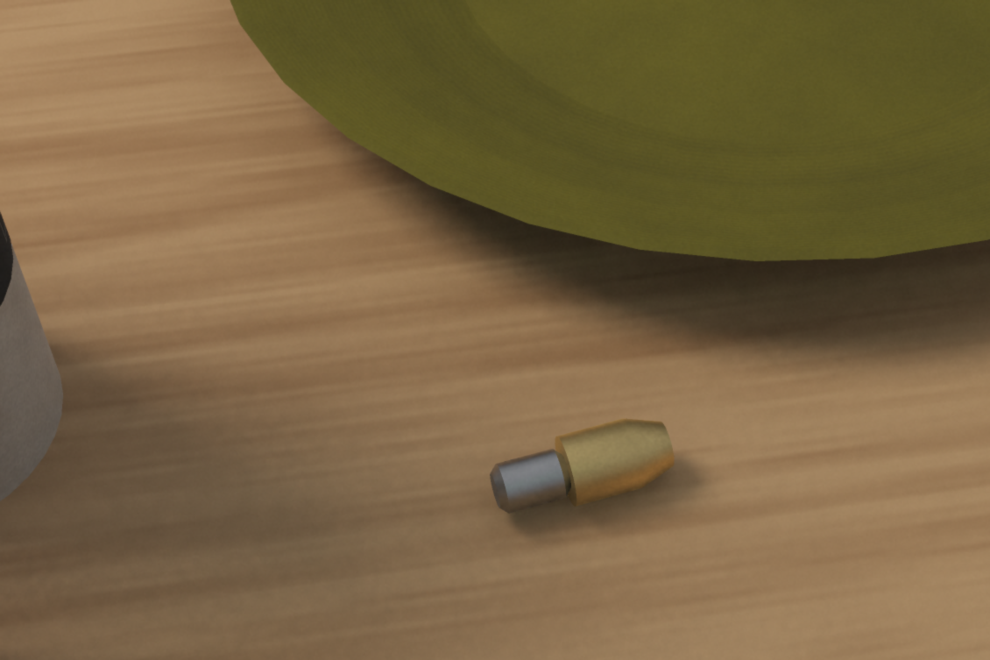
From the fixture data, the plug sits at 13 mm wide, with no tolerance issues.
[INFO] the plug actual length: 33 mm
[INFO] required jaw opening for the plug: 13 mm
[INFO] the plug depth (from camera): 337 mm
